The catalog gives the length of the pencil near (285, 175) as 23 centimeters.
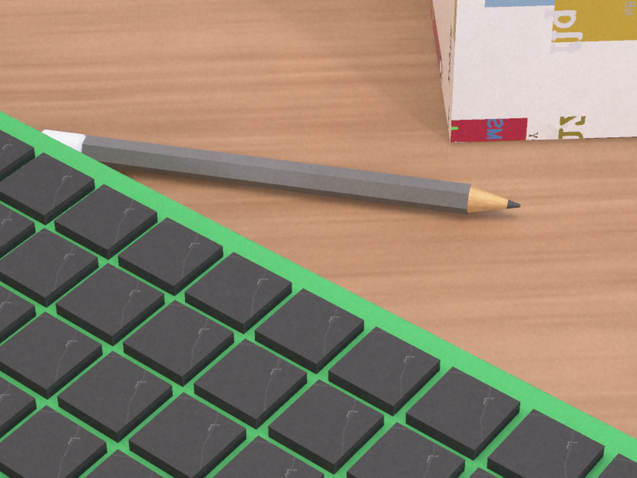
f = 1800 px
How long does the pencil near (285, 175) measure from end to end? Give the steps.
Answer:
Actual span = 23.0 cm (your figure)
Answer: 23.0 cm
